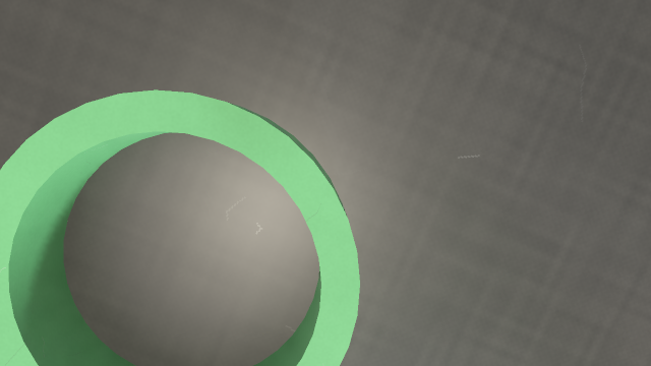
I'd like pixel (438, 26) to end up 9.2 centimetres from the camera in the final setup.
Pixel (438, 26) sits 12.8 centimetres from the camera.
